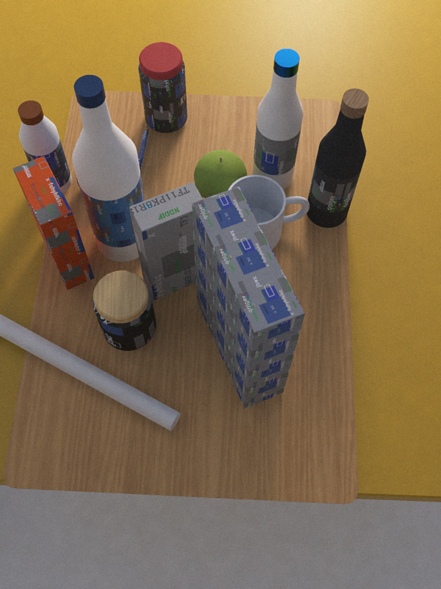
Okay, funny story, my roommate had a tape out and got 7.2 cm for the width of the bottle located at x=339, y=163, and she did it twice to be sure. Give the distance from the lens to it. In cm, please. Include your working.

Real size ≈ 7.2 cm, as given
Endpoints: (318, 151), (362, 164)
Size in the image = √((362 − 318)² + (164 − 151)²) = 46 px
Focal length ≈ 690 px
Depth = focal length × real size ÷ size in the image = 690 × 7.2 ÷ 46 = 108.0 cm
